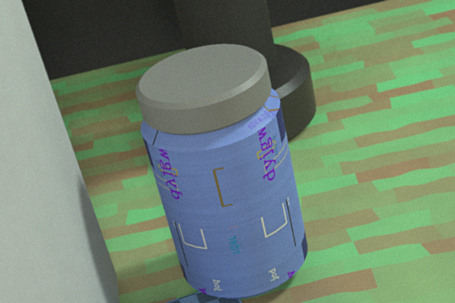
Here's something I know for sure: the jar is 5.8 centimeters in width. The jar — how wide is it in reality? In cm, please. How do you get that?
Real size ≈ 5.8 cm (as stated)
There's nothing to calculate: the width is 5.8 cm.
